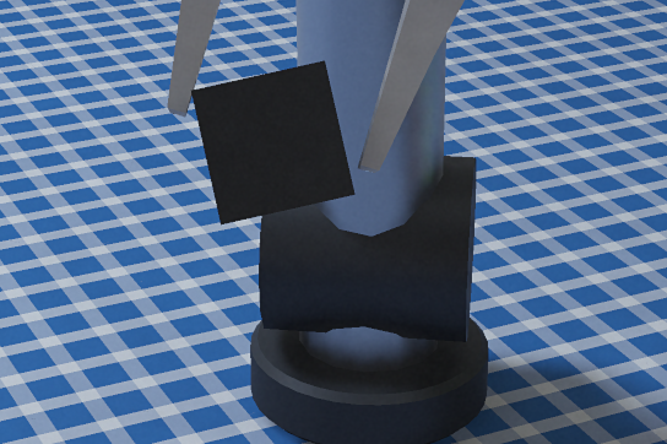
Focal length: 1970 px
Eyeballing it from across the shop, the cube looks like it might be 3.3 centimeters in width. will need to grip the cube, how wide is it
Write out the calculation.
Distance ≈ 61.9 cm
Edges: (207, 157), (338, 127)
Apparent span = √((338 − 207)² + (157 − 127)²) = 134 px
True span = distance × apparent span ÷ focal length = 61.9 × 134 ÷ 1970 = 4.2 cm
